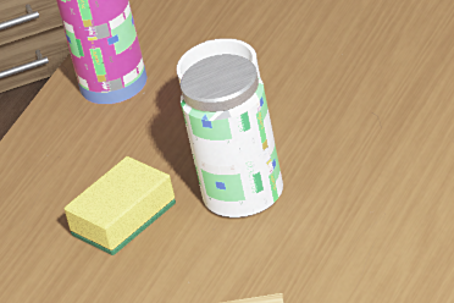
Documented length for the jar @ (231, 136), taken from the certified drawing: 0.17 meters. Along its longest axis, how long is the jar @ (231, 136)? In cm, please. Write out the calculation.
Real size = 17.0 cm, as given
Answer: 17.0 cm
